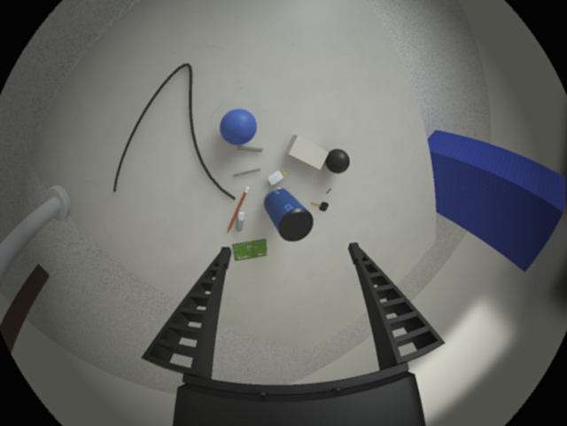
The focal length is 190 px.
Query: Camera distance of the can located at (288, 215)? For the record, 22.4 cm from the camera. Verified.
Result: 22.4 cm
